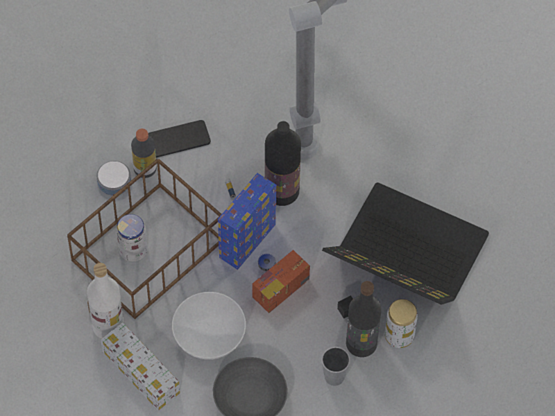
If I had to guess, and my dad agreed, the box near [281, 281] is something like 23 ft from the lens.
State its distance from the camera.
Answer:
approx. 16.5 ft
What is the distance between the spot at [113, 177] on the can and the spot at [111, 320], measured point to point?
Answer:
approx. 1.4 ft
